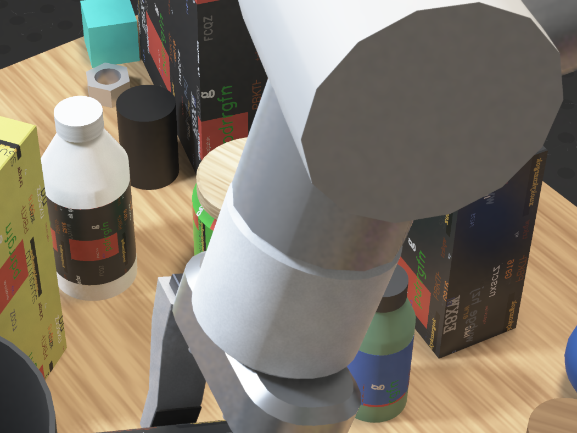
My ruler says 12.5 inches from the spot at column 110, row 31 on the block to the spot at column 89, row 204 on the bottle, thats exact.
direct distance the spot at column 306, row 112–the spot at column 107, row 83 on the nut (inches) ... 34.7
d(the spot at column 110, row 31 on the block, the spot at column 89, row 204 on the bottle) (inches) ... 12.5
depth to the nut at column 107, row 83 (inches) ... 52.2
